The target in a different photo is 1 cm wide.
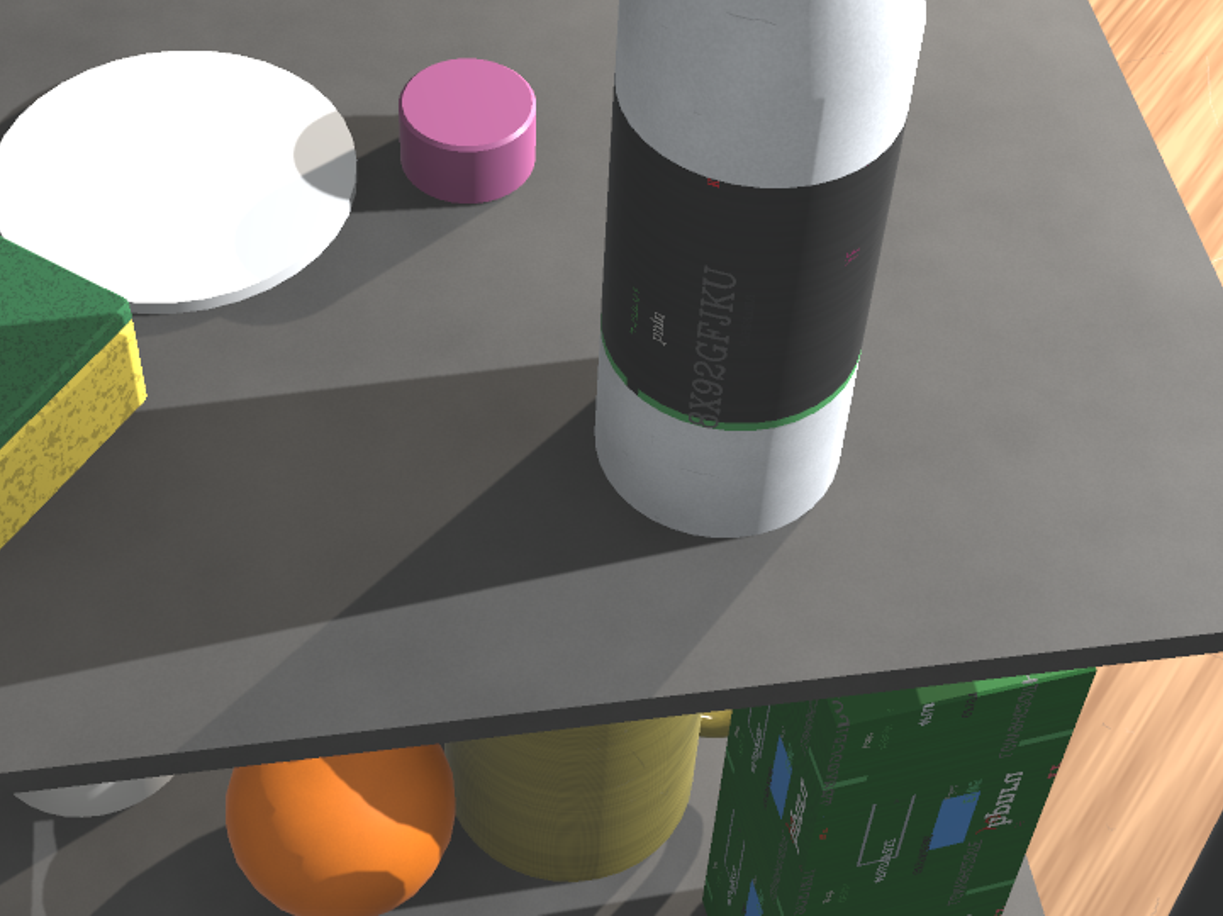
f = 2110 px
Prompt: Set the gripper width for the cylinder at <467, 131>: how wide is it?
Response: ~3.5 cm

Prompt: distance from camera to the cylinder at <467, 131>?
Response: ~55.1 cm

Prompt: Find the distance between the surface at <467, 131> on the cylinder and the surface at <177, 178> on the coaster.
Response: ~7.8 cm

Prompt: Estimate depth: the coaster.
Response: ~55.7 cm

